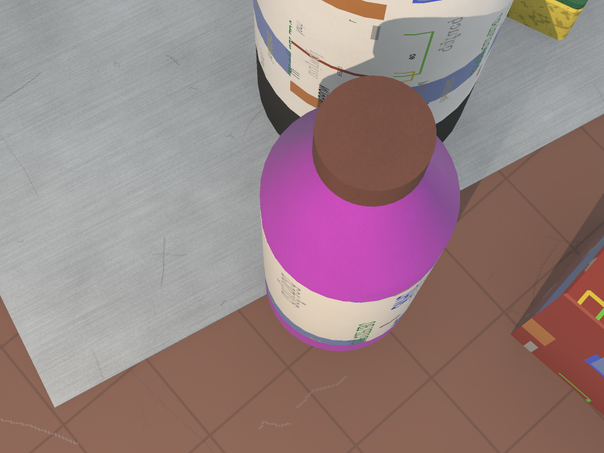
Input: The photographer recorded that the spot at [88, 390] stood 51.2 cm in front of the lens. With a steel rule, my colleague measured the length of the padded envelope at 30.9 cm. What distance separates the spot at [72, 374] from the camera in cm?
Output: 51.3 cm.
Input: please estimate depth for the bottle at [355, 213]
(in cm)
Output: 34.7 cm.
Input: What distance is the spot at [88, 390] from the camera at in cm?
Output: 51.2 cm.
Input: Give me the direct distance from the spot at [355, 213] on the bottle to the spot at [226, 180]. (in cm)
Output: 20.4 cm.
